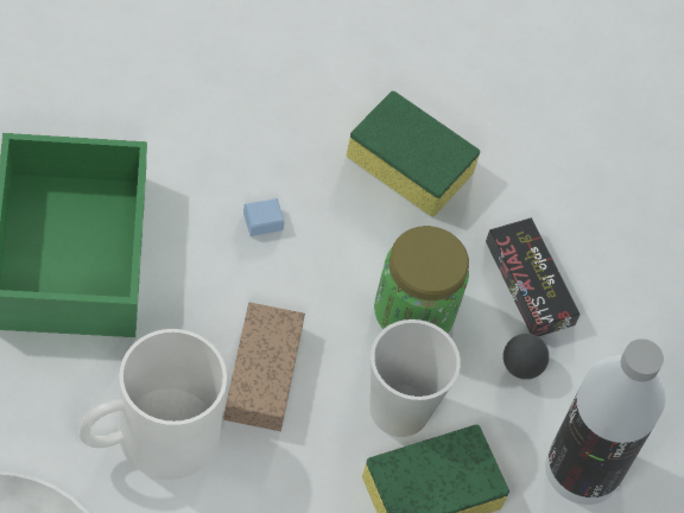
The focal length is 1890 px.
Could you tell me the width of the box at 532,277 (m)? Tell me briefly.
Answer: The true width of the box at 532,277 is 0.05m.
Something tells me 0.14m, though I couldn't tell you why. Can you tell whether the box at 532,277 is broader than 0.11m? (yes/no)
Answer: No.
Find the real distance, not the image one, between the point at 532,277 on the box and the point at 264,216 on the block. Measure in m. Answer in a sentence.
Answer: The 3D distance between the point at 532,277 on the box and the point at 264,216 on the block comes to 0.24m.
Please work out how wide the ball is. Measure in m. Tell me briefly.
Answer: The ball has a width of 0.04m.
